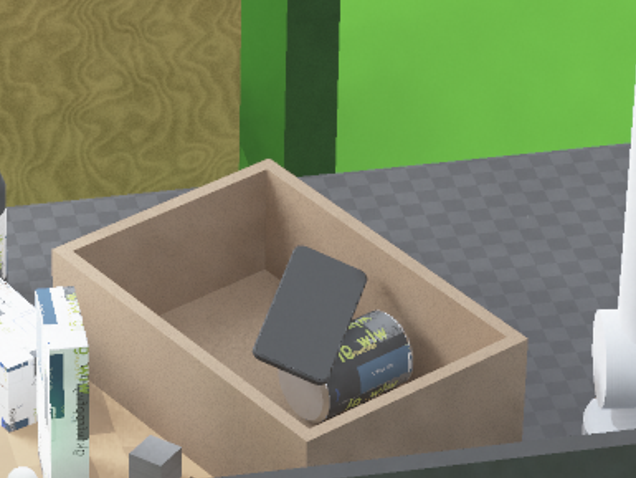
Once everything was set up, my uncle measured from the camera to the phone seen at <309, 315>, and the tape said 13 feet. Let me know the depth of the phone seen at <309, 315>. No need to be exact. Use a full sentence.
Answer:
The phone seen at <309, 315> has a depth from the camera of 13 feet.
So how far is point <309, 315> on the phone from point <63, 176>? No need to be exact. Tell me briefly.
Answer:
Point <309, 315> on the phone and point <63, 176> are 4 feet apart.
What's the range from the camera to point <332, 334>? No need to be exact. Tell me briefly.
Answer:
Along the camera's viewing axis, point <332, 334> is 13 feet out.
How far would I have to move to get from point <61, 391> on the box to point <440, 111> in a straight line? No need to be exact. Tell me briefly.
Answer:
Point <61, 391> on the box and point <440, 111> are 7 feet apart.
